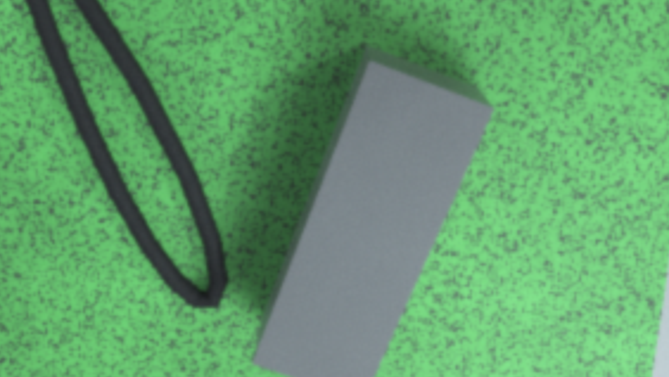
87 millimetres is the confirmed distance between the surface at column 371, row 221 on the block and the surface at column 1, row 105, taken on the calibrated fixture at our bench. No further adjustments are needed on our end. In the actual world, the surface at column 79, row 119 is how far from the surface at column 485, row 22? The straight-line distance between the surface at column 79, row 119 and the surface at column 485, row 22 is 89 millimetres.
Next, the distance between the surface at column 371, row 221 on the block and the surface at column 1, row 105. Between the surface at column 371, row 221 on the block and the surface at column 1, row 105, the distance is 87 millimetres.
